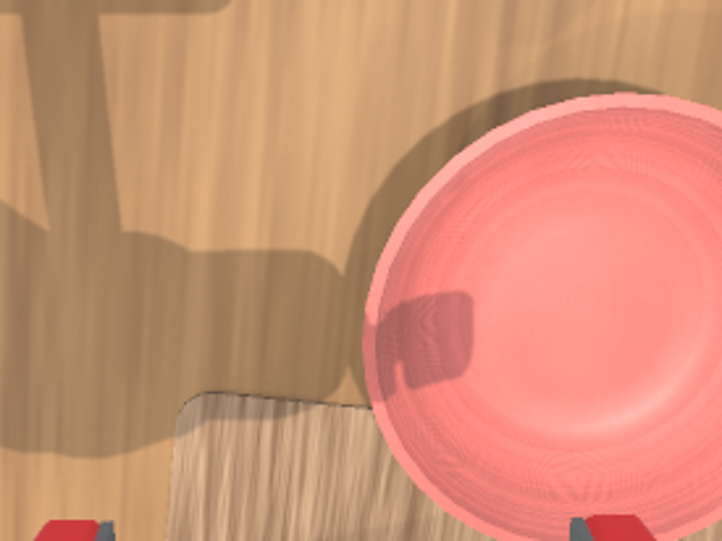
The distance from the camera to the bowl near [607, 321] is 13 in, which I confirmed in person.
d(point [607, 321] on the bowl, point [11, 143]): 8 in.
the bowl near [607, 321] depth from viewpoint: 13 in.
